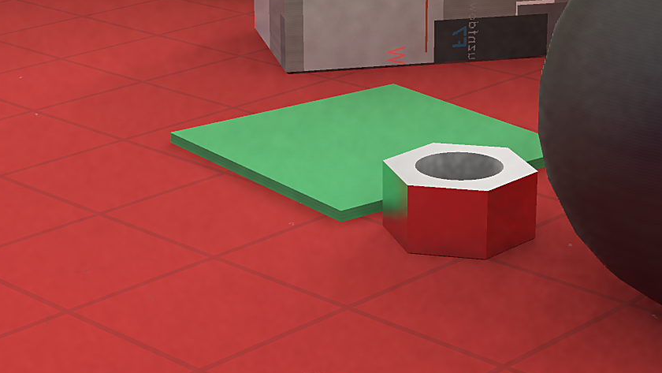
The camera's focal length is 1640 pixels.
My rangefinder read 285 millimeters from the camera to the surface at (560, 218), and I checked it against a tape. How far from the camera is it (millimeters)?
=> 285 millimeters.
